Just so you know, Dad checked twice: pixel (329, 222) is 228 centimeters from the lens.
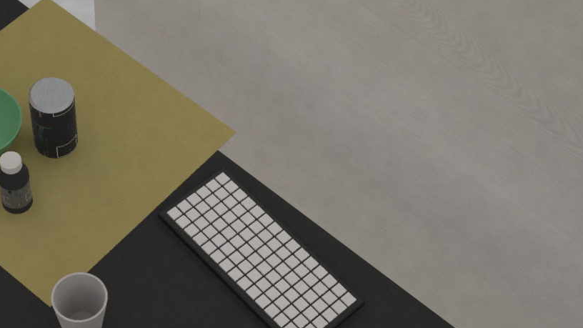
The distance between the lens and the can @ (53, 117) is 168 centimeters.
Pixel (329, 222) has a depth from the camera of 228 centimeters.
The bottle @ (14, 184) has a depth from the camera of 165 centimeters.
